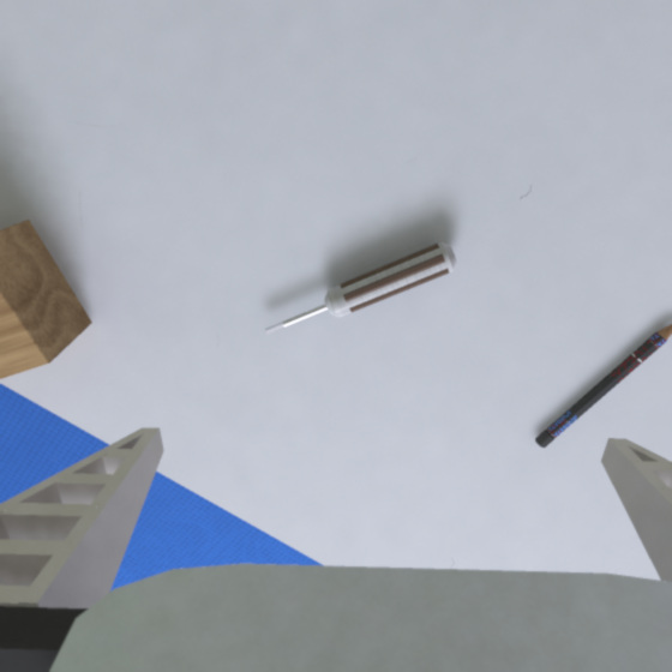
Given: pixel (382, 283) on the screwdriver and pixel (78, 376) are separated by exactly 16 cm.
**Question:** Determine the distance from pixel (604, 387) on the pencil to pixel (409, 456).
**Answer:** 10.4 cm

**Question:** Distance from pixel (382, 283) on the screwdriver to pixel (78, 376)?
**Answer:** 16 cm

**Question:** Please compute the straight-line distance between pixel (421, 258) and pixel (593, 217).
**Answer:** 7.6 cm

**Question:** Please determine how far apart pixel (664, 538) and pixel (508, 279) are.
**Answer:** 15.2 cm

